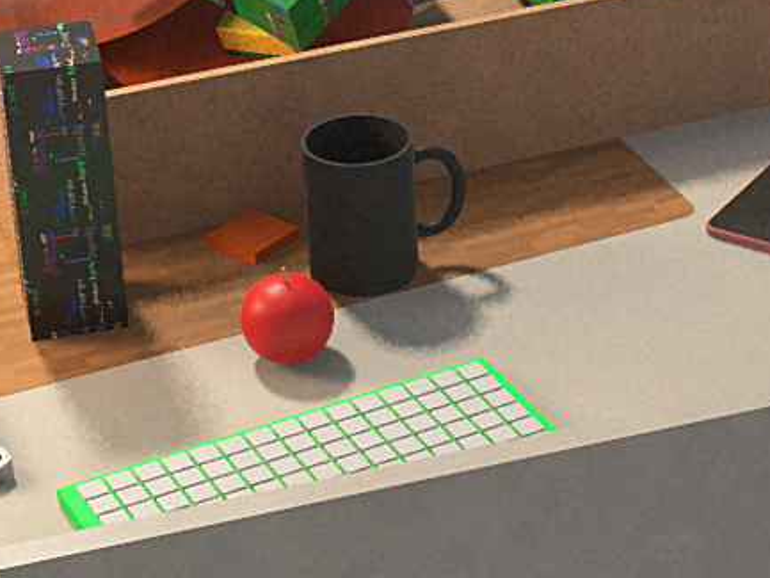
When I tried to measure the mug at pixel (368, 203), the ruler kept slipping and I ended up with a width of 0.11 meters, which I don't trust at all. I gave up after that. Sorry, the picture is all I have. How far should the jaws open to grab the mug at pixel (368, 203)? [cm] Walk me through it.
Depth ≈ 213.2 cm
Edges: (306, 208), (464, 198)
Span in the image = √((464 - 306)² + (208 - 198)²) = 158 px
Focal length ≈ 3070 px
True span = depth × span in the image / focal length = 213.2 × 158 / 3070 = 11.0 cm
